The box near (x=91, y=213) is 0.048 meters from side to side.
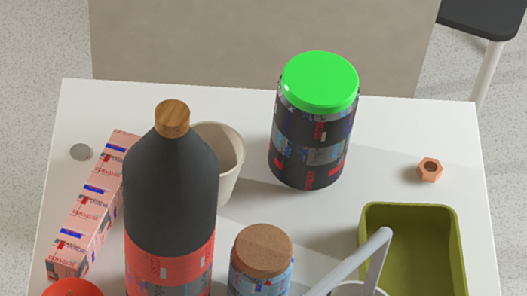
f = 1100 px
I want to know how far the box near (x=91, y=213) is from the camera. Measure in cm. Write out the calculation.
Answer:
Physical size ≈ 4.8 cm (given)
Endpoints: (77, 199), (113, 218)
Size in the image = √((113 − 77)² + (218 − 199)²) = 41 px
Distance from the camera = focal length × physical size ÷ size in the image = 1100 × 4.8 ÷ 41 = 128.8 cm
